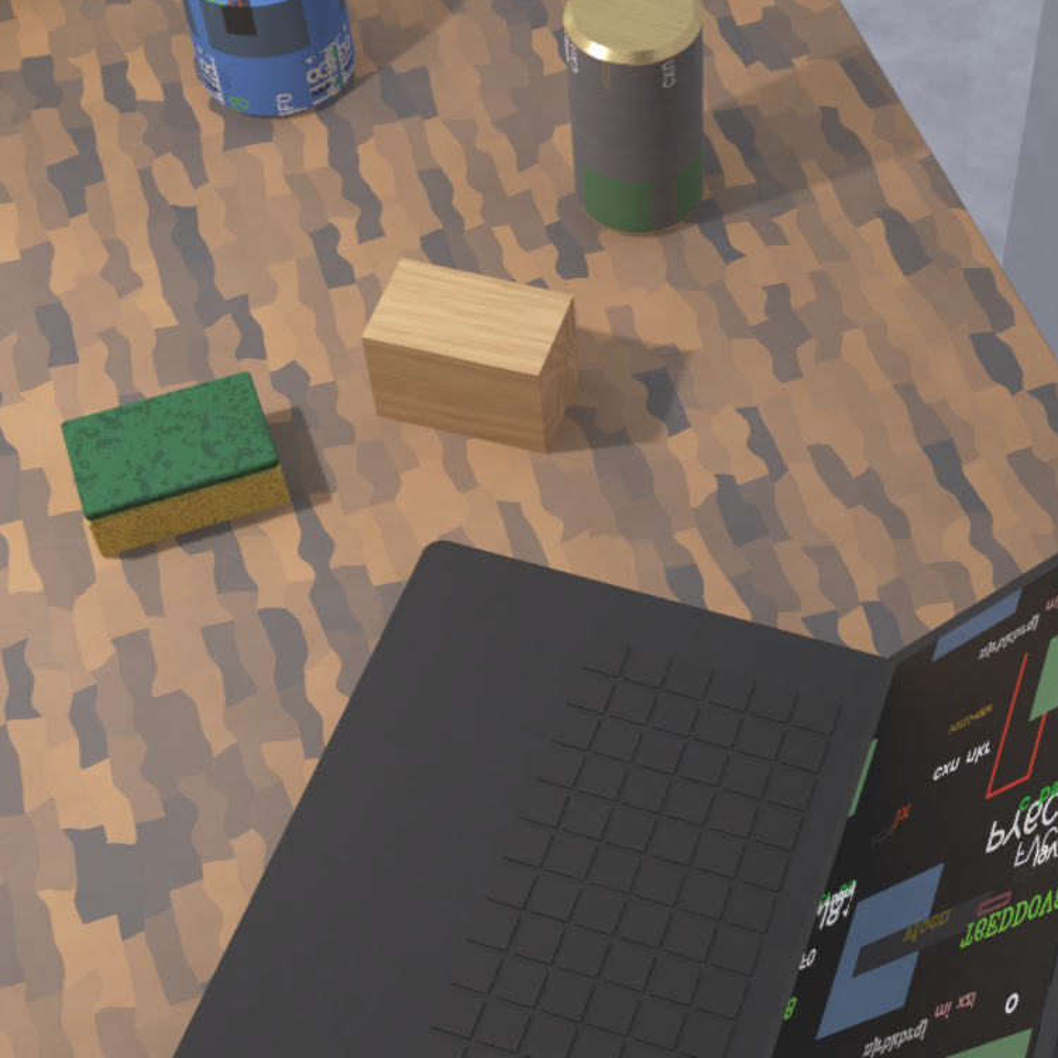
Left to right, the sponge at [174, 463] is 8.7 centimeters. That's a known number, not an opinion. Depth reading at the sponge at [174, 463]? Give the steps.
Real size ≈ 8.7 cm, as given
Edge pixels: (78, 490), (271, 436)
Apparent size = √((271 - 78)² + (490 - 436)²) = 200 px
Focal length ≈ 2150 px
Depth = focal length × real size / apparent size = 2150 × 8.7 / 200 = 93.5 cm
